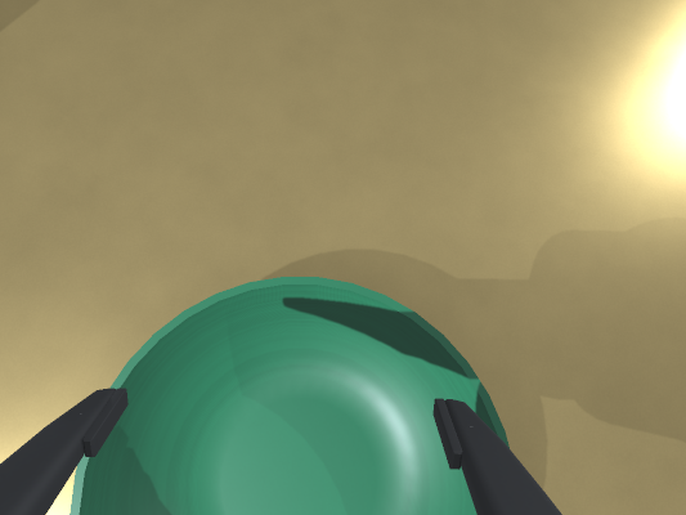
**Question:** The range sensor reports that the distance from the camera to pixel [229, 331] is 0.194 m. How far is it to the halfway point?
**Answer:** 0.097 m

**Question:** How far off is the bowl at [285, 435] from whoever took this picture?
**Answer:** 0.201 m

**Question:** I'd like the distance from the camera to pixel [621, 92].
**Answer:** 0.267 m

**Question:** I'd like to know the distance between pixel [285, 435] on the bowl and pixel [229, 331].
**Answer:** 0.048 m

